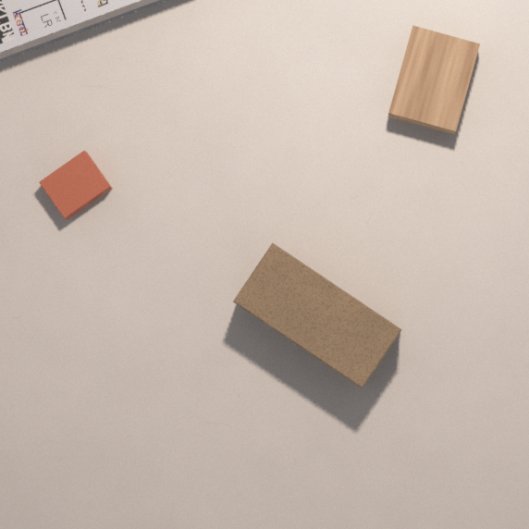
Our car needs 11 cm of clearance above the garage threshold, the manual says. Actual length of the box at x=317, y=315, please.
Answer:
about 8.2 cm
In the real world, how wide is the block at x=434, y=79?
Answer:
about 3.7 cm
